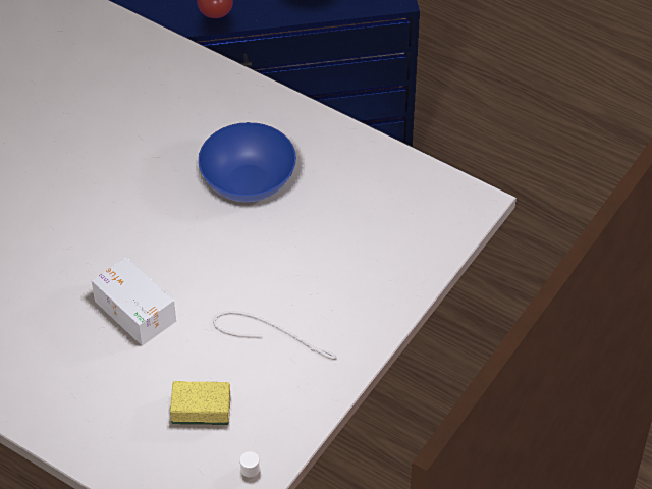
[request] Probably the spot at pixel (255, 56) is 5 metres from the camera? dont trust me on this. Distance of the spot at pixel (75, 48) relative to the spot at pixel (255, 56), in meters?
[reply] Roughly 0.59 metres in a straight line.
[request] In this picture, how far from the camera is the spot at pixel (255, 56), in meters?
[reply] About 3.74 metres.
